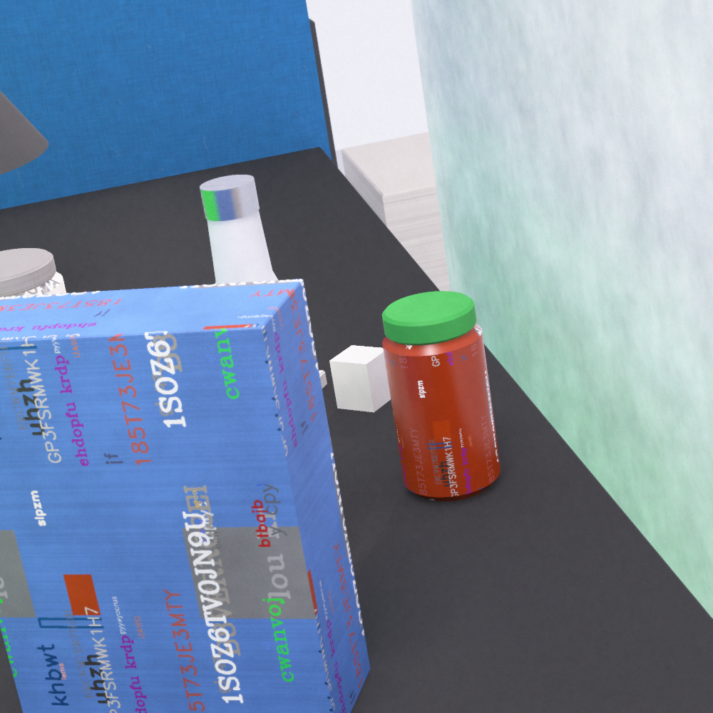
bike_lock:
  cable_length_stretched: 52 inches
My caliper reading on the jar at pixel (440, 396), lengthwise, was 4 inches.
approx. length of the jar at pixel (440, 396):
4 inches
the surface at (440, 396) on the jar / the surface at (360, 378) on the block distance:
5.6 inches
